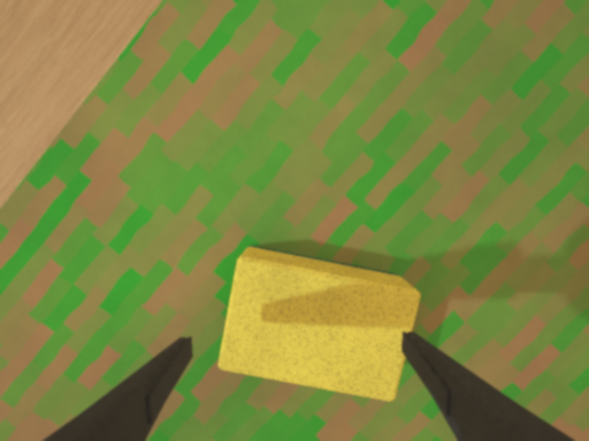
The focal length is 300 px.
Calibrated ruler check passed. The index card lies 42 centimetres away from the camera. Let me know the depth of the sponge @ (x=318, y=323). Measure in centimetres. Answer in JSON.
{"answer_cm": 17.1}
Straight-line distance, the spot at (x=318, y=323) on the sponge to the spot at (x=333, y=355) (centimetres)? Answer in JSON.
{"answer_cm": 2.1}
